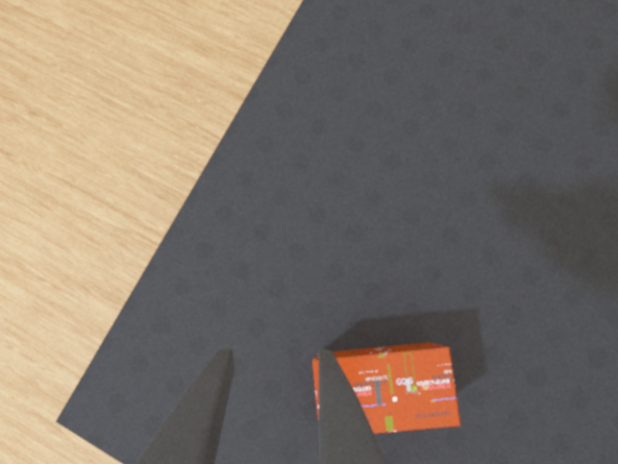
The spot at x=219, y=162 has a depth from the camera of 44.3 centimetres.
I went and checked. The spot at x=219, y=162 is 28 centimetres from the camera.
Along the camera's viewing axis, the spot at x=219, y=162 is 28 centimetres out.
